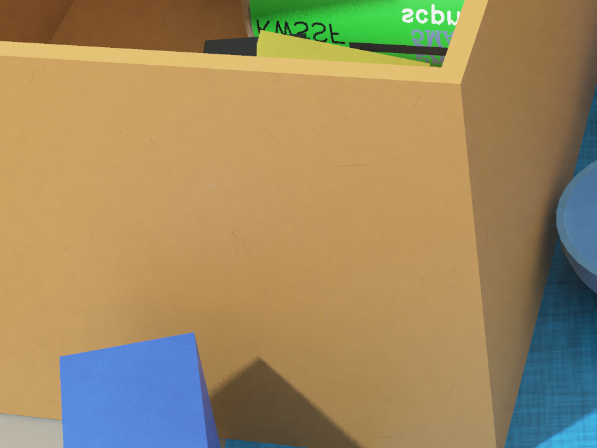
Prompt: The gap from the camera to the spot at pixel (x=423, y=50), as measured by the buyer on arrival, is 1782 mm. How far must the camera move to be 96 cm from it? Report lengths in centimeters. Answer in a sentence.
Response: That would be 82.2 cm.

